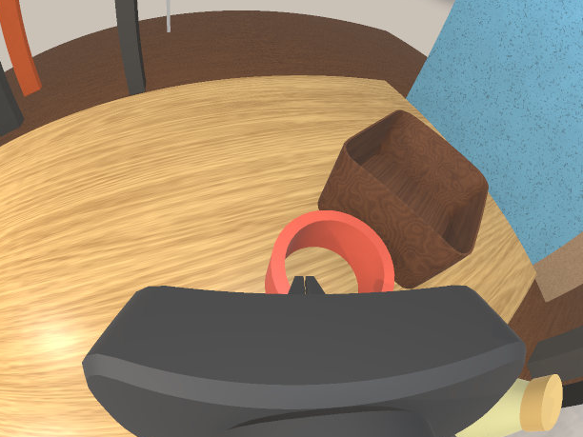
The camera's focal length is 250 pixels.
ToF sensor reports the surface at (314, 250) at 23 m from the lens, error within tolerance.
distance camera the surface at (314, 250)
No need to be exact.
Roughly 23 cm. The 23 m figure must have the wrong number or unit.
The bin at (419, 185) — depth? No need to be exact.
around 31 cm
